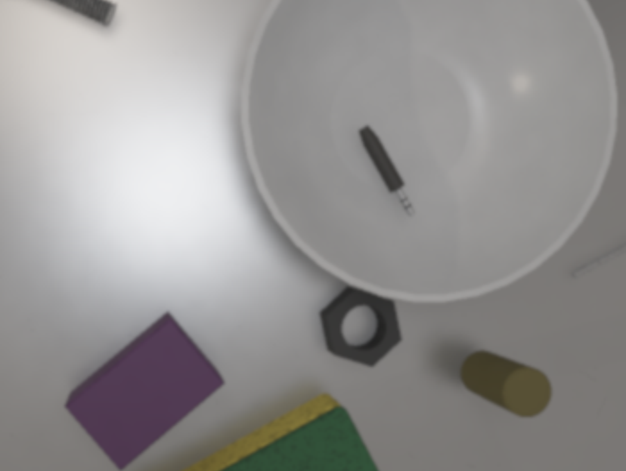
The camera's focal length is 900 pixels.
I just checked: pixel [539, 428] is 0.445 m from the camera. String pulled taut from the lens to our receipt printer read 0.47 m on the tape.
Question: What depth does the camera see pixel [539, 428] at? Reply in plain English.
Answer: Depth: 0.445 m.

